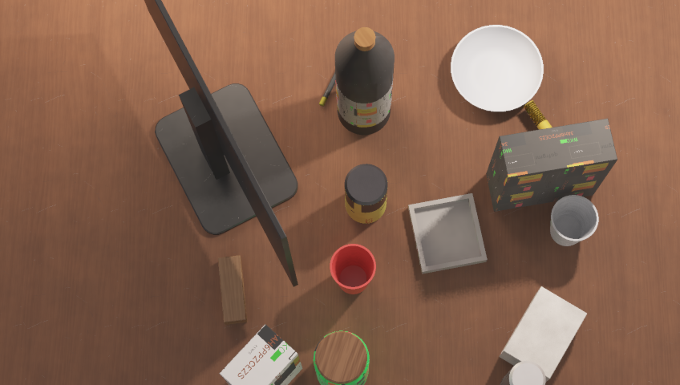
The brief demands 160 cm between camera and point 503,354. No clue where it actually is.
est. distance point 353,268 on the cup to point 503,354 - 27 cm
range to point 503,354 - 191 cm
